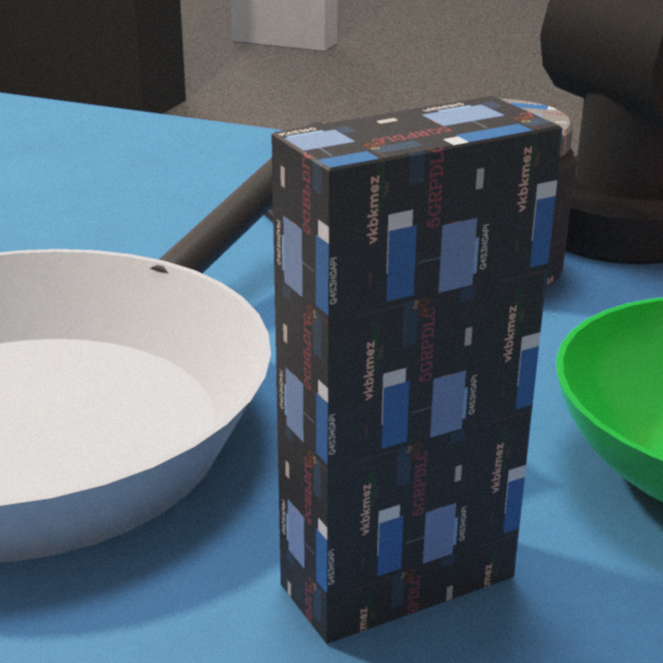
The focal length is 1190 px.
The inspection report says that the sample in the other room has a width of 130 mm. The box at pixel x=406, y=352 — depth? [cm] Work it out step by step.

Real size ≈ 9.3 cm
Opposite edges: (276, 372), (536, 367)
Size in the image = √((536 − 276)² + (372 − 367)²) = 260 px
Distance = focal length × real size / size in the image = 1190 × 9.3 / 260 = 42.6 cm
